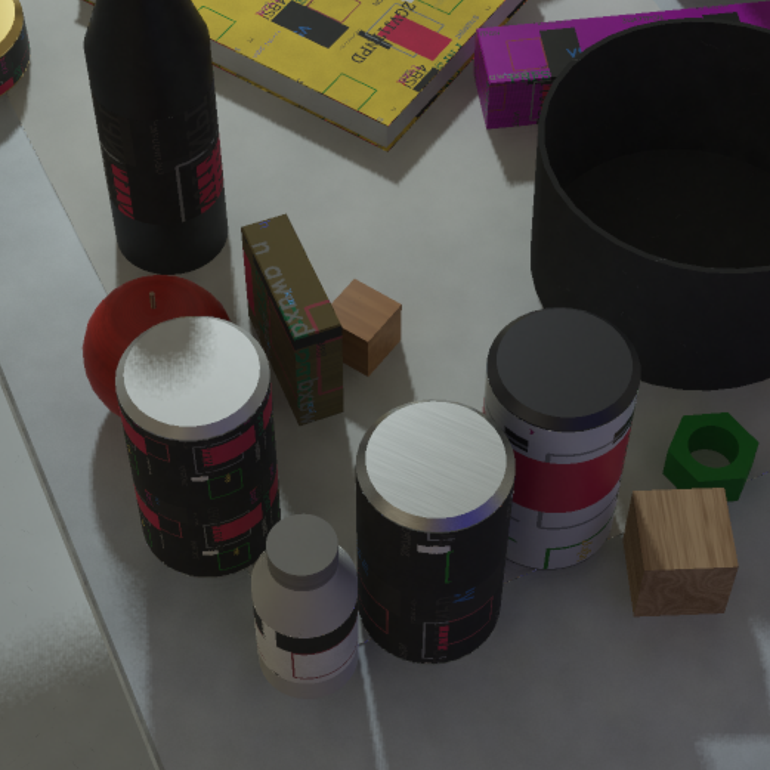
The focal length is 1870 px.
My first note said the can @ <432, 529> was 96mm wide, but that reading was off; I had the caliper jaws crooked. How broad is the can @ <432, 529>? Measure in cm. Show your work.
Depth ~ 78.5 cm
Edge pixels: (356, 532), (507, 532)
Size in pixels = 507 - 356 = 151 px
Real size = depth * size in pixels / focal length = 78.5 * 151 / 1870 = 6.3 cm
